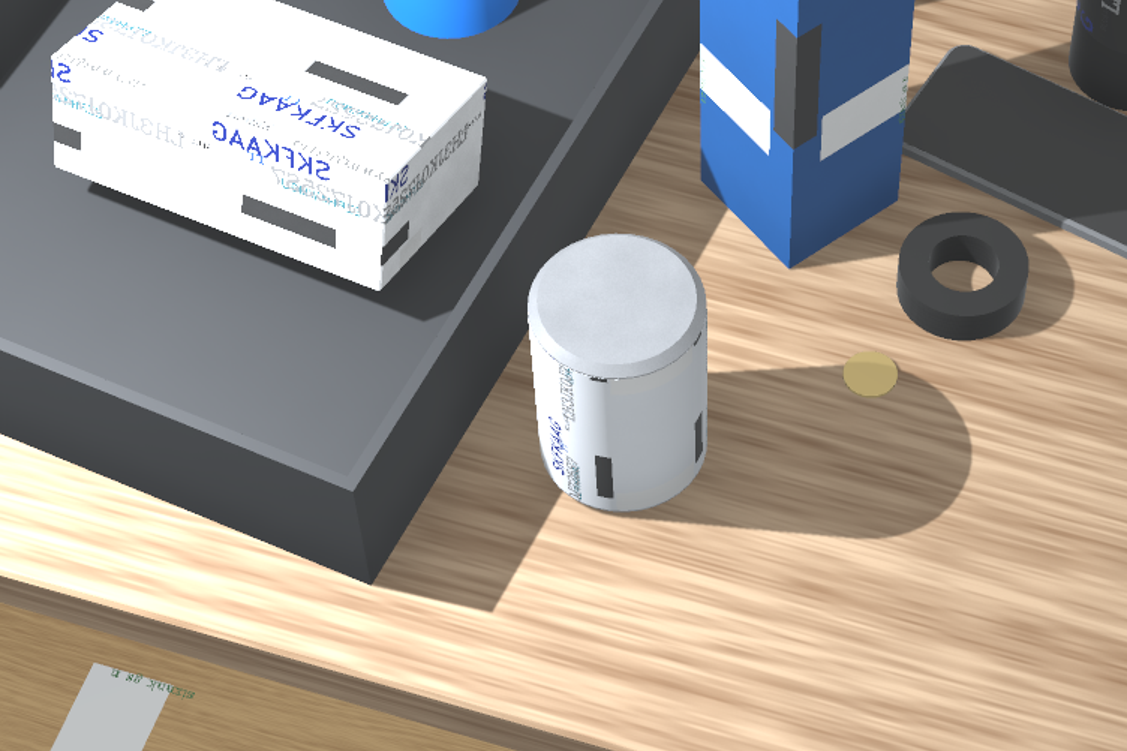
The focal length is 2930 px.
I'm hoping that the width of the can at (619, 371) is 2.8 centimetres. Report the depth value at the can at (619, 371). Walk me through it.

Actual span ≈ 7.2 cm
Edge pixels: (534, 373), (706, 373)
Span in pixels = 706 − 534 = 172 px
Depth = focal length × actual span / span in pixels = 2930 × 7.2 / 172 = 122.7 cm
